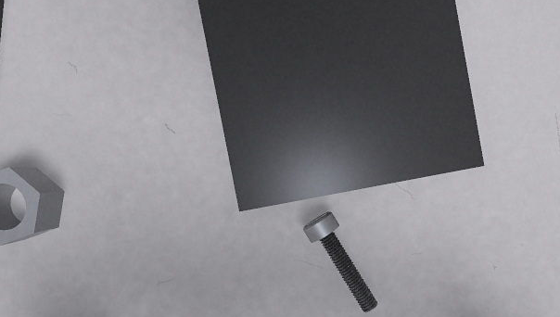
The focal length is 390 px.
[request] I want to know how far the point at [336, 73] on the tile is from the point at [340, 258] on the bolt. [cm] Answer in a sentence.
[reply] It's about 5.2 centimeters.
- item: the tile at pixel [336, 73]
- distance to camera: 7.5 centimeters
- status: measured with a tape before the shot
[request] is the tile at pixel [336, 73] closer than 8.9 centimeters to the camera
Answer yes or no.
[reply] yes
